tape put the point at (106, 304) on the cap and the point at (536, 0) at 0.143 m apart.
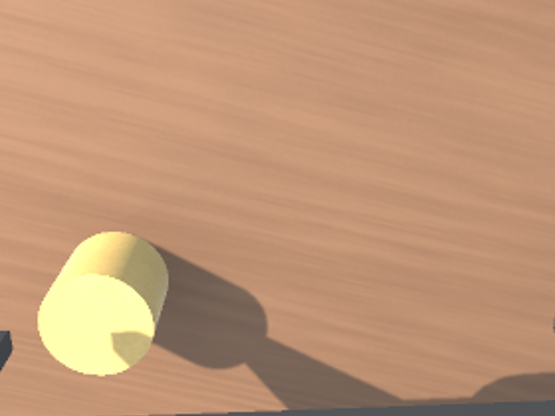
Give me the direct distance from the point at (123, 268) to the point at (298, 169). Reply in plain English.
0.057 m
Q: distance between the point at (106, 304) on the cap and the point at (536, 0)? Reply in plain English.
It comes to 0.143 m.
